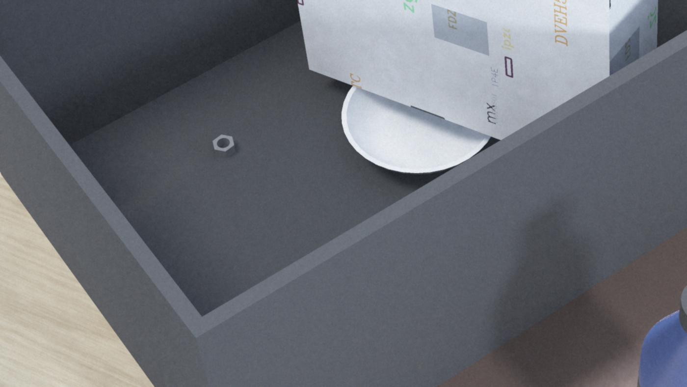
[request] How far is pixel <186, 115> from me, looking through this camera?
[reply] 106.1 cm
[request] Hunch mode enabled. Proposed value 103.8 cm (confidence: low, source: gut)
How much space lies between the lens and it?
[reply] 106.1 cm
